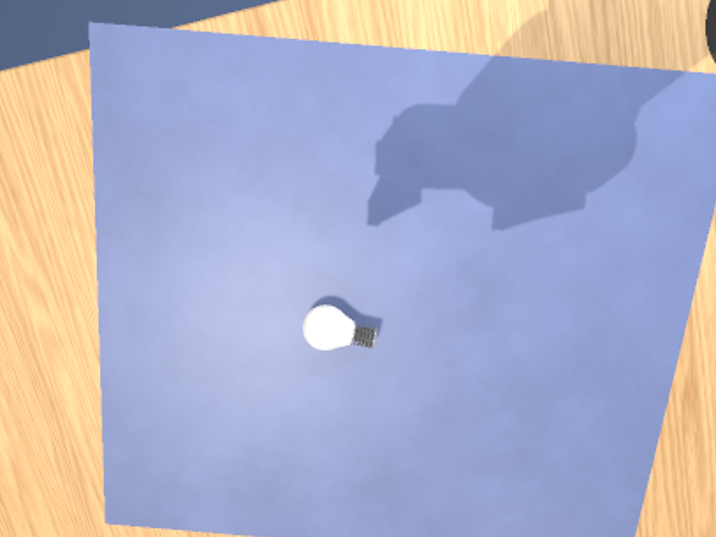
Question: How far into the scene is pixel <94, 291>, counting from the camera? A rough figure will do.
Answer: 0.42 m.

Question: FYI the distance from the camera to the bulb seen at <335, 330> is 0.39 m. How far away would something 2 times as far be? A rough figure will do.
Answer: 0.78 m.

